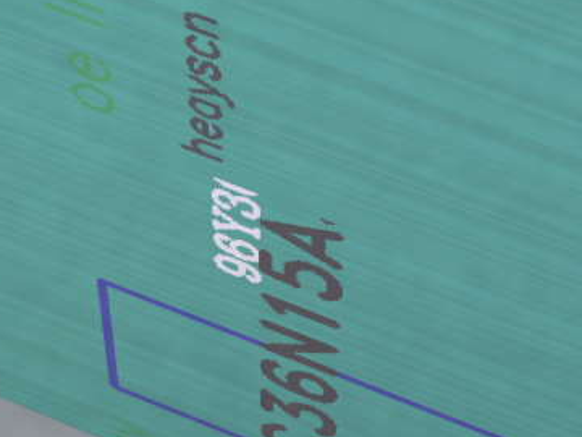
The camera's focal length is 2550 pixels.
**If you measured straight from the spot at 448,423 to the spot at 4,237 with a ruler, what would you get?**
~0.078 m.

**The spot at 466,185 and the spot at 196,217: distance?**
~0.055 m.

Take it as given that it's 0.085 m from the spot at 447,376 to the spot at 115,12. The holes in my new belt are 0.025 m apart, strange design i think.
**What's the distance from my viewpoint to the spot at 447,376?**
~0.394 m.

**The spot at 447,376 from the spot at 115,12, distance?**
0.085 m.

